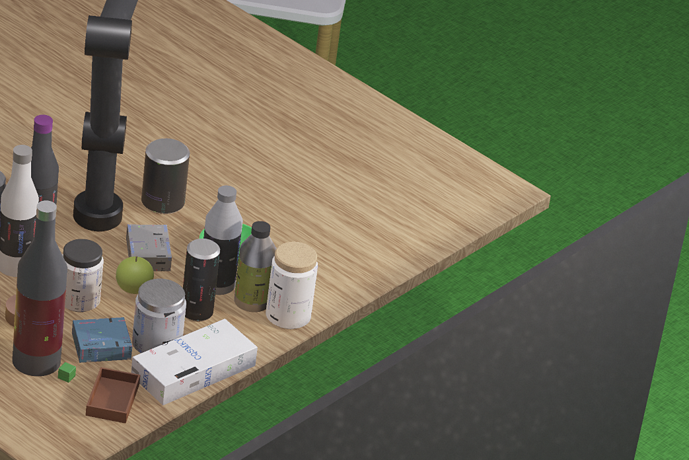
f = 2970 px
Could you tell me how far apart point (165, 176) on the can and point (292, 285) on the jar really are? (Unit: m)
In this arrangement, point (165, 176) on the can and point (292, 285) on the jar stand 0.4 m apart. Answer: 0.4
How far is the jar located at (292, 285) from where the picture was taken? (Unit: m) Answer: 5.3
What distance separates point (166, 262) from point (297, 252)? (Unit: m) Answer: 0.3
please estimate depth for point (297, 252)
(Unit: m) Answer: 5.3
